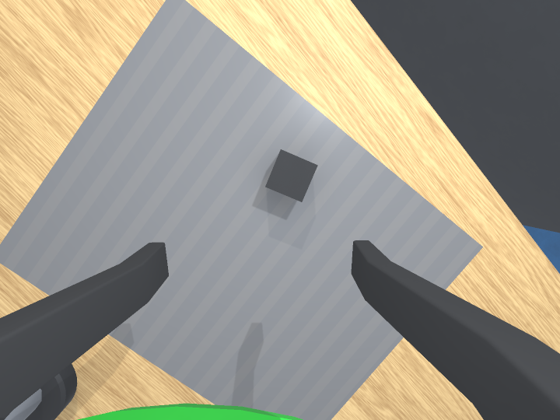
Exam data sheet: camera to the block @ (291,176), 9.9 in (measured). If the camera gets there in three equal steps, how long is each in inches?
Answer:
3.3 in.
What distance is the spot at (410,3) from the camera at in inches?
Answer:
26.9 in.
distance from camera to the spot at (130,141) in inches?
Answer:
11 in.
